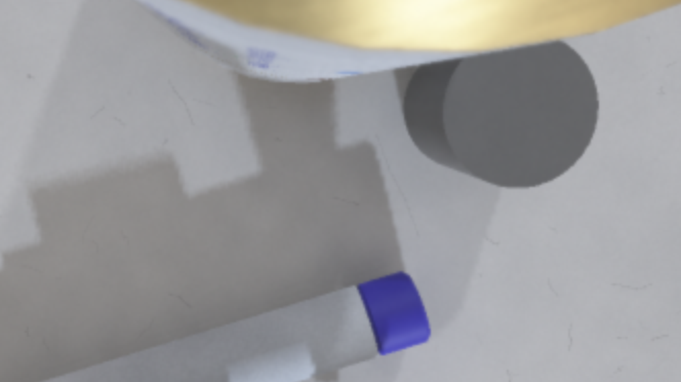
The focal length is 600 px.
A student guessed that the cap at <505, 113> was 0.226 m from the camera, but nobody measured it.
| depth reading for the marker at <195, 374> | 0.127 m |
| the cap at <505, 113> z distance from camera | 0.115 m |
